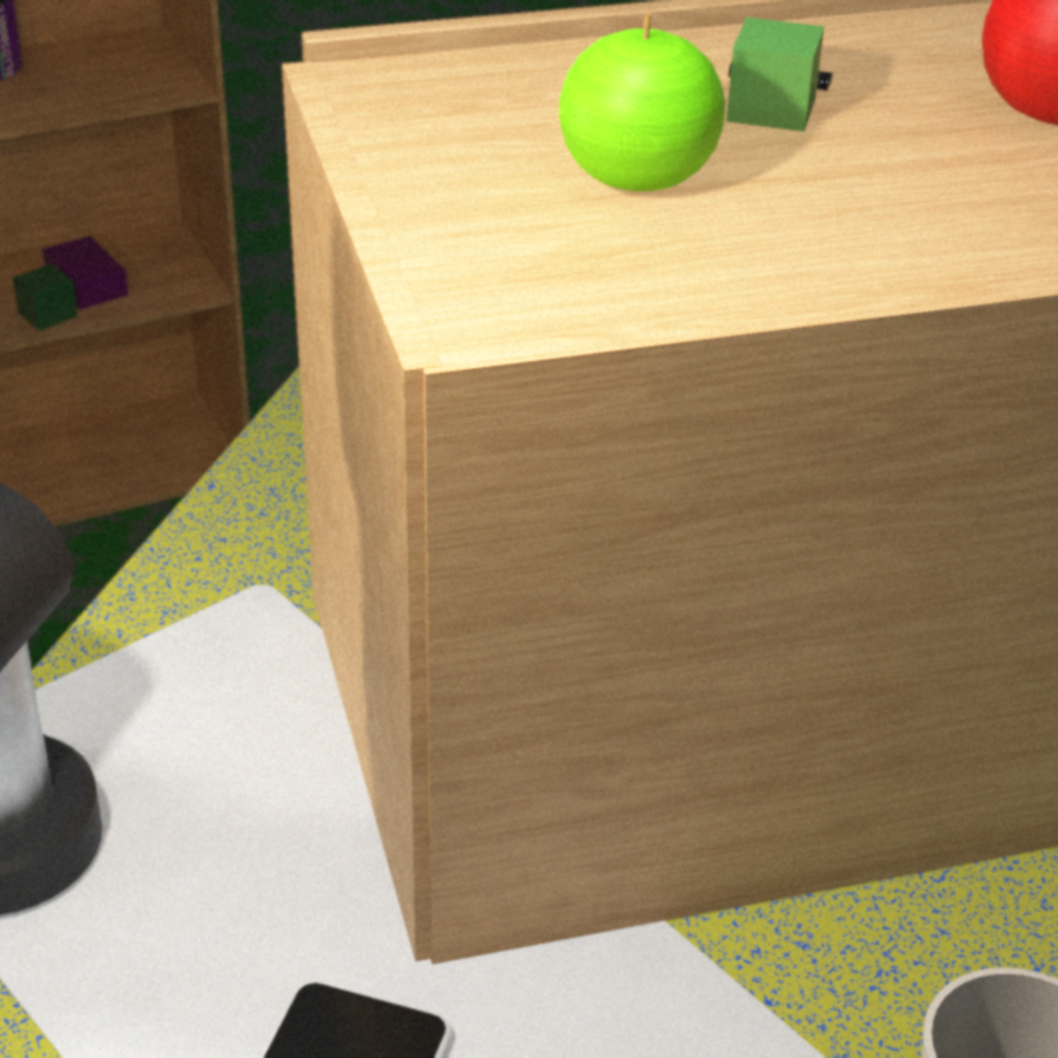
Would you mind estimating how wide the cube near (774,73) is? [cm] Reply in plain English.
roughly 3.8 cm
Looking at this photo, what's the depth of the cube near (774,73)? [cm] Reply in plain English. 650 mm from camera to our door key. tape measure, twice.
85.5 cm from the camera.
